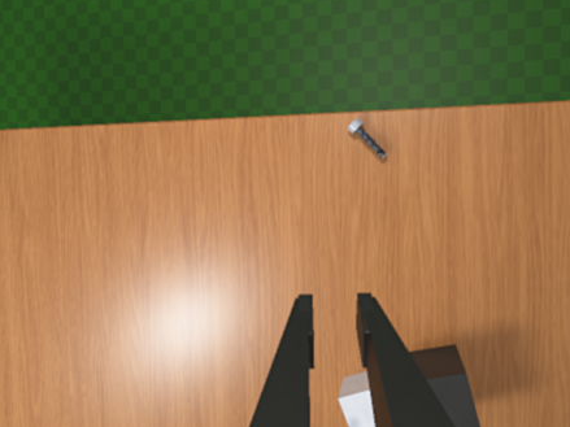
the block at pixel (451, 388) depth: 33.5 cm.
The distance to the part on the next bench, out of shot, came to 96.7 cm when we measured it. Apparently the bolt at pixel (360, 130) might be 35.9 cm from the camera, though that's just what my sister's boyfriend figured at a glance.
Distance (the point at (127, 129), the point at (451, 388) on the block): 42.3 cm.
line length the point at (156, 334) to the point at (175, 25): 96.5 cm.
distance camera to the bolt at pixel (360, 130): 38.3 cm.
